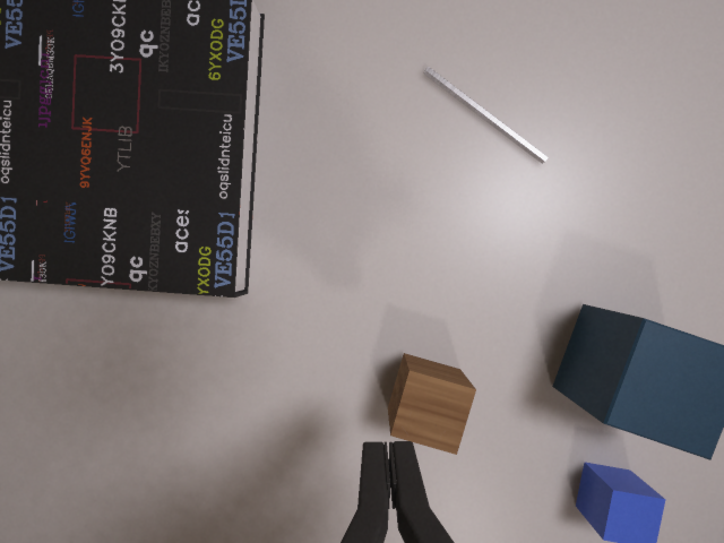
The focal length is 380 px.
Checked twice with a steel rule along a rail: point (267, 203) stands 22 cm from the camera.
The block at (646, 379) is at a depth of 16.9 cm.
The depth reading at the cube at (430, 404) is 18.8 cm.
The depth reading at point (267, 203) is 22 cm.
